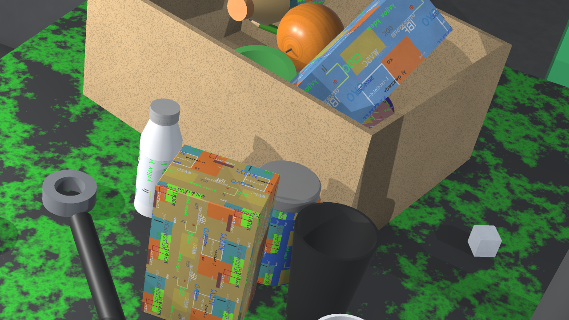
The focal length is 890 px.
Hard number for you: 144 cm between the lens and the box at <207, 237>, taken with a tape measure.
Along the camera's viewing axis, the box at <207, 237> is 144 cm out.
